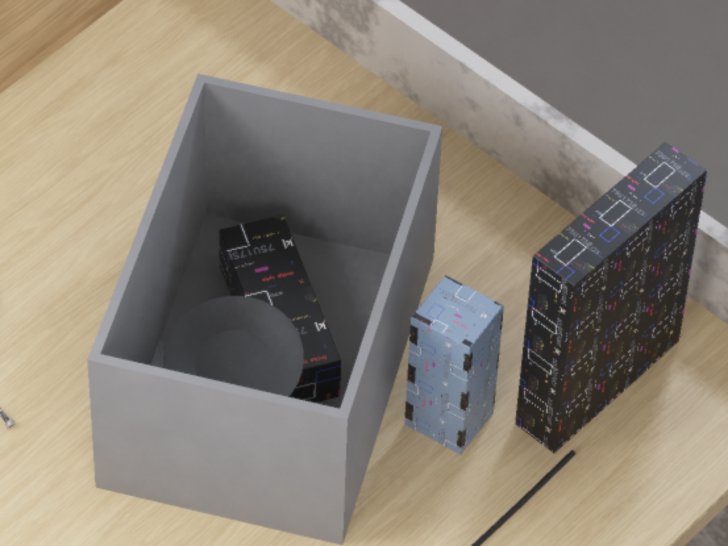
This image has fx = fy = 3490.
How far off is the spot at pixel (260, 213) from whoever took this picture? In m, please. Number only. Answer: 3.73
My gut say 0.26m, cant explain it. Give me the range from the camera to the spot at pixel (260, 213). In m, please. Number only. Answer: 3.73
